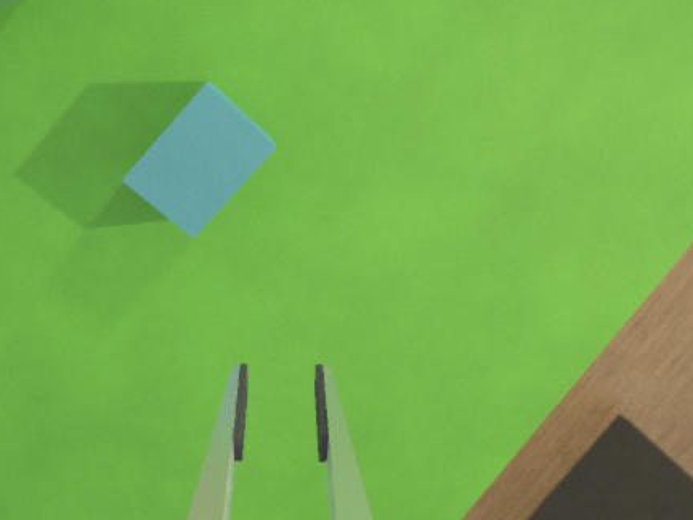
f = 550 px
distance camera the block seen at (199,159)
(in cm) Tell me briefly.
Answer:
21.9cm, roughly.
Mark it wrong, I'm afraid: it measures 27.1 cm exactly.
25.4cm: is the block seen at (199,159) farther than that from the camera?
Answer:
yes
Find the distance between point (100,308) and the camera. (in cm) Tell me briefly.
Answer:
Depth: 33.1cm.
